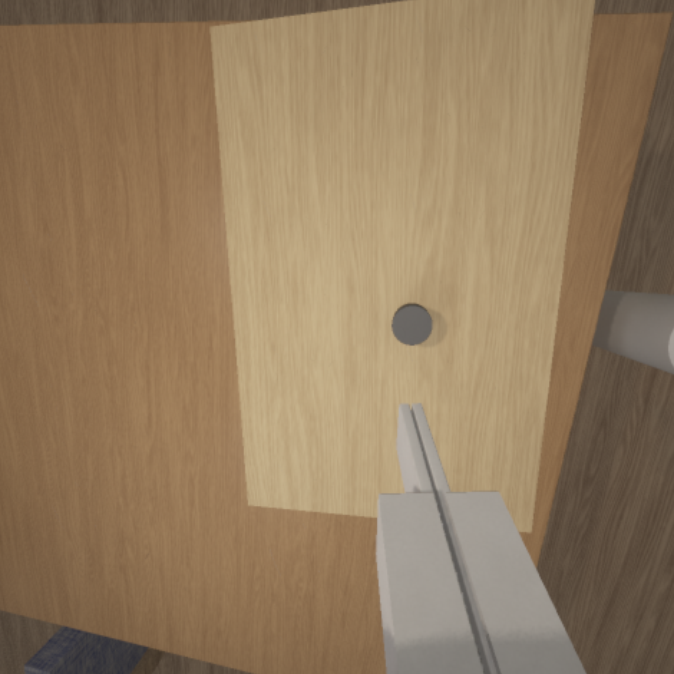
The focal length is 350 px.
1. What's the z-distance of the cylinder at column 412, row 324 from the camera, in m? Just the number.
0.382
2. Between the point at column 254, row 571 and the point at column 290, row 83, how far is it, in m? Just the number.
0.661
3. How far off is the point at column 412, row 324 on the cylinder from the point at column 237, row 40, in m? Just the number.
0.369
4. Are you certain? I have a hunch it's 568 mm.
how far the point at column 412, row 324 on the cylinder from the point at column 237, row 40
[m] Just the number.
0.369
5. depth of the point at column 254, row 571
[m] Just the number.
0.526
